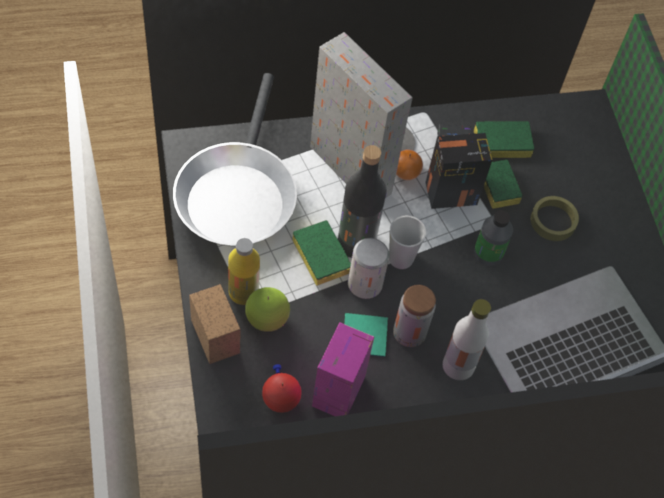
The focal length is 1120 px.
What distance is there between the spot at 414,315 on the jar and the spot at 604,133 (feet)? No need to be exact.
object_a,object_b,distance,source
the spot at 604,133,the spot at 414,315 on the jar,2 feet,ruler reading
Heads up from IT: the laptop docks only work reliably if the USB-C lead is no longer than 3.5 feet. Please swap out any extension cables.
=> 2 feet
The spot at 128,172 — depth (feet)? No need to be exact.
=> 9 feet
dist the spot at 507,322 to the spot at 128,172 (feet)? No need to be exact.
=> 4 feet
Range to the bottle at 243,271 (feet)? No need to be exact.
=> 6 feet
